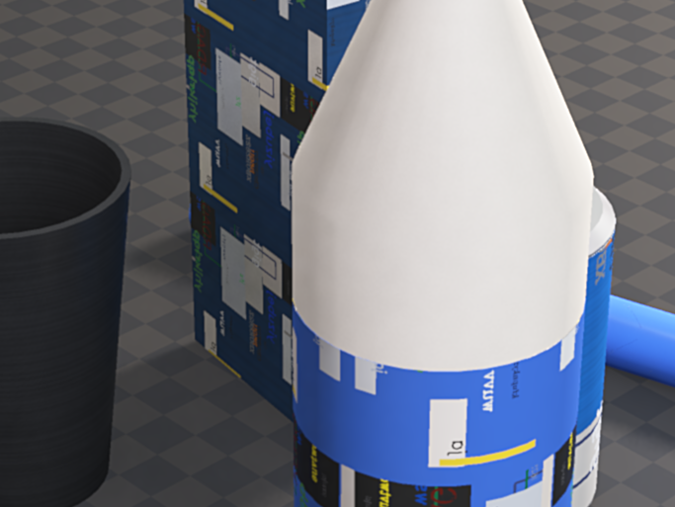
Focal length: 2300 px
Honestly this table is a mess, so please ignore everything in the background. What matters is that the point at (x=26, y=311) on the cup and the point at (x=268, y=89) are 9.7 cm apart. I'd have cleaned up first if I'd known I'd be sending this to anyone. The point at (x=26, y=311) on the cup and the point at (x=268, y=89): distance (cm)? 9.7
